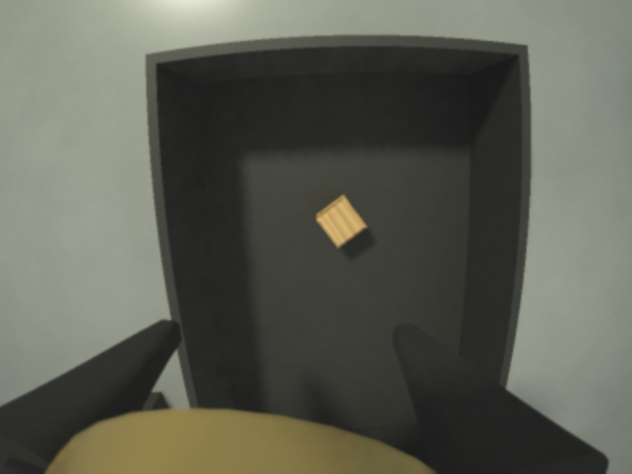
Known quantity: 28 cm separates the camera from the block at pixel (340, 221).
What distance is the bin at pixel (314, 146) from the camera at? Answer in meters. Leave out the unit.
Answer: 0.293
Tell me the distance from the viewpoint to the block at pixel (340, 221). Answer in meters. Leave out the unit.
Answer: 0.28
